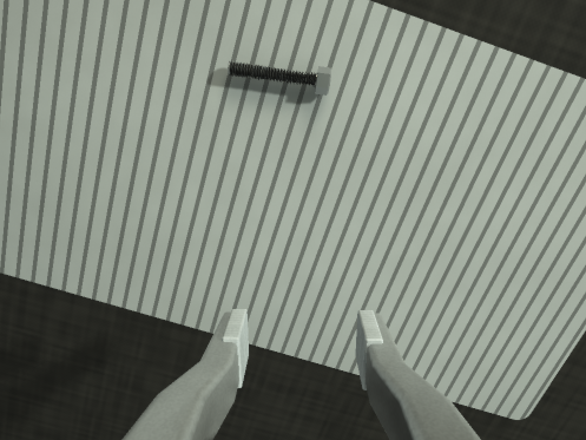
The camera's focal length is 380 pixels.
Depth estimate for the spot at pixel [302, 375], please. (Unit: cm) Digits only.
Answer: 28
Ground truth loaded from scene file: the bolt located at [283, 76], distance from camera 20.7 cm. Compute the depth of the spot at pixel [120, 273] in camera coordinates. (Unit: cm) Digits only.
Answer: 25.6
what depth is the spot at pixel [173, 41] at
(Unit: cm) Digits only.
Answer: 21.1
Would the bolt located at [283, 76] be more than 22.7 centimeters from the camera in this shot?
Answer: Nope
